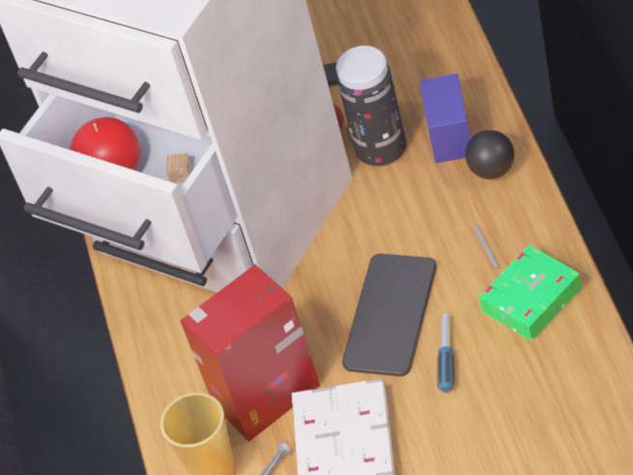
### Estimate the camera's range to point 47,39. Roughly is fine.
7 ft

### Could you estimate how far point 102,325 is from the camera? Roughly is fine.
11 ft

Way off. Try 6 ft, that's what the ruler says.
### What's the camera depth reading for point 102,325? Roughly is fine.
6 ft

